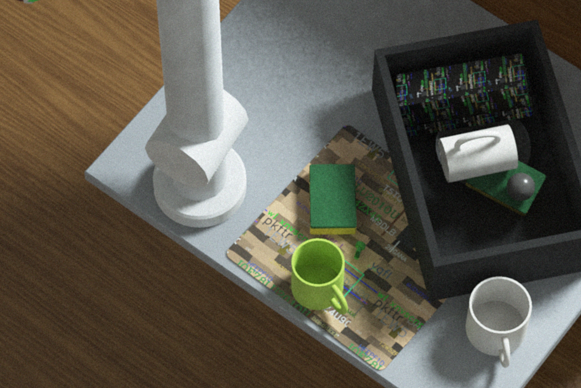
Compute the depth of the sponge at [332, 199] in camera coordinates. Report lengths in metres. 3.66 metres.
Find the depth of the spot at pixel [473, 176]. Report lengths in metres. 3.59 metres.
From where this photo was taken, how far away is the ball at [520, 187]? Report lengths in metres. 3.58 metres.
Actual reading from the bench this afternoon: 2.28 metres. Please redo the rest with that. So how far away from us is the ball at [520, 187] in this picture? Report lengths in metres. 2.28 metres.
